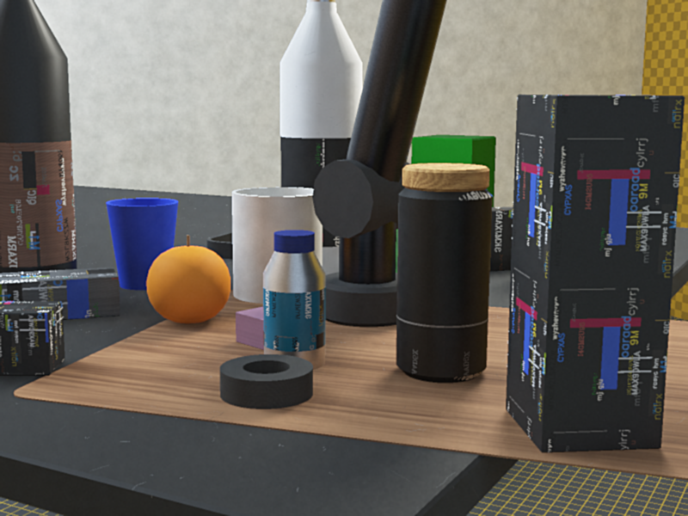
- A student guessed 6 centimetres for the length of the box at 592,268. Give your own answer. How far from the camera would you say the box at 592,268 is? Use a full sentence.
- The camera is separated from the box at 592,268 by 52.3 centimetres.
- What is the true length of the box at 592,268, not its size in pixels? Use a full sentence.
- The longest visible dimension of the box at 592,268 is 20 centimetres.
